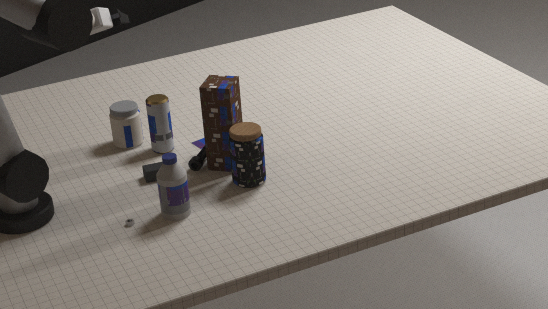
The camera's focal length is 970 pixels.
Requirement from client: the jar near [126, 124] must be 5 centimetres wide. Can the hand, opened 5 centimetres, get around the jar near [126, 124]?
no
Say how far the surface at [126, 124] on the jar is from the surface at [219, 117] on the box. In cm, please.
~28 centimetres
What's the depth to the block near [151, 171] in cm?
~214 centimetres
